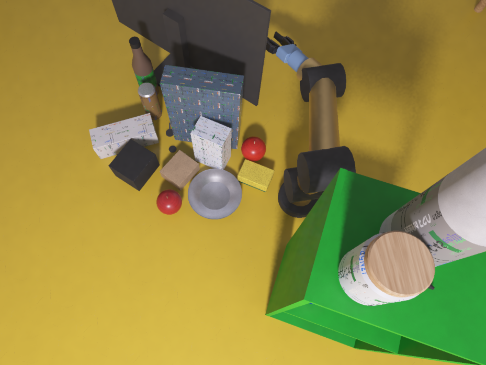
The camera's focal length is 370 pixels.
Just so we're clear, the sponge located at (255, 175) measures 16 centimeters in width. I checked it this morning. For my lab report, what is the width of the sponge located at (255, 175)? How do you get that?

Actual size: about 16.0 cm, as given
There's nothing to calculate: the width is 16.0 cm.
